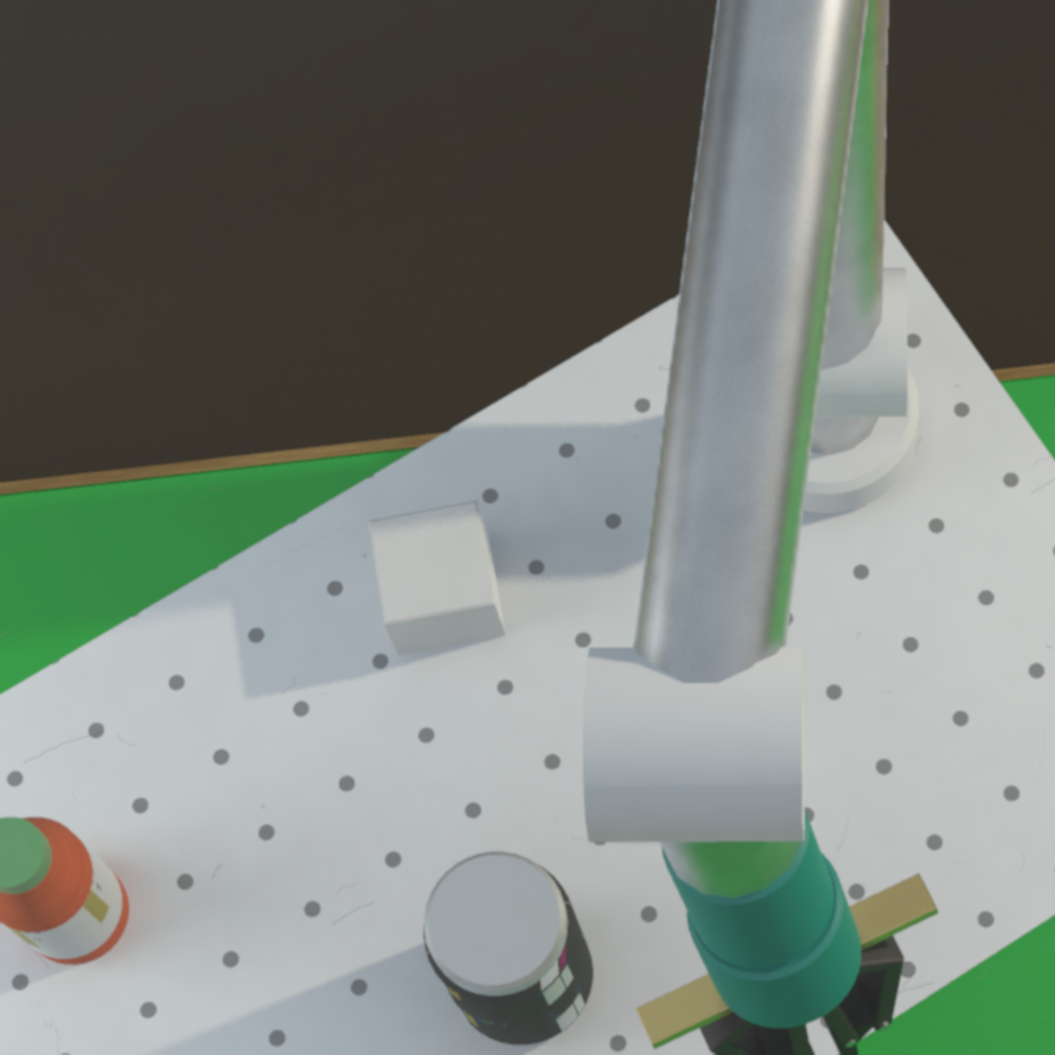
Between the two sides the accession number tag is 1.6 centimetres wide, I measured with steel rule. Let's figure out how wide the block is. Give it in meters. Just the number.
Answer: 0.05
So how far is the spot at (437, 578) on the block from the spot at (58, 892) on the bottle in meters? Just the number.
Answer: 0.22
